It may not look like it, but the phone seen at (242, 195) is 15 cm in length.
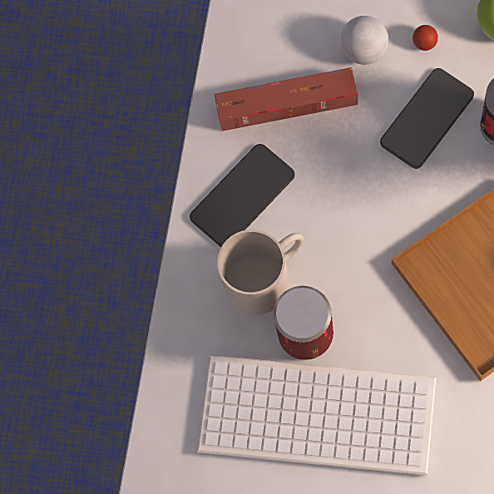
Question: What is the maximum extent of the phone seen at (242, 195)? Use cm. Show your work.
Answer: Real size = 15.0 cm (given)
Answer: 15.0 cm
